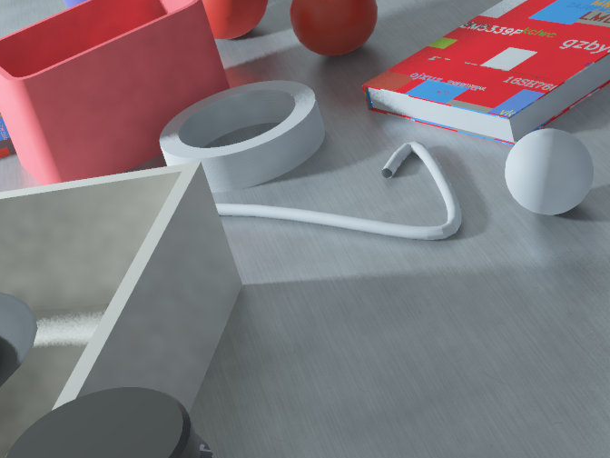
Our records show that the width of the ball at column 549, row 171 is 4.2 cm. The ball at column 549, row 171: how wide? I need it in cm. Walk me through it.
Actual size = 4.2 cm (given)
No estimate is needed, so the answer is 4.2 cm.
